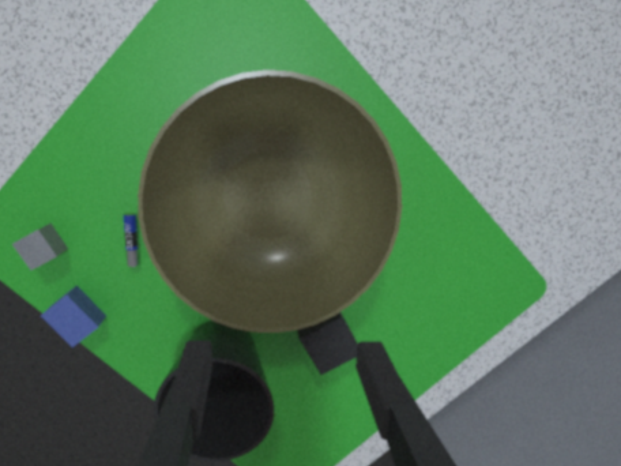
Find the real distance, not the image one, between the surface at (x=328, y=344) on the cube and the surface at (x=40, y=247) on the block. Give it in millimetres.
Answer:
Approximately 246 millimetres.
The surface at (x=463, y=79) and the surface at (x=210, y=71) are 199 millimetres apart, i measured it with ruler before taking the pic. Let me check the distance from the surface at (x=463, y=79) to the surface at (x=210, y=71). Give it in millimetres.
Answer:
Straight line: 199 millimetres.
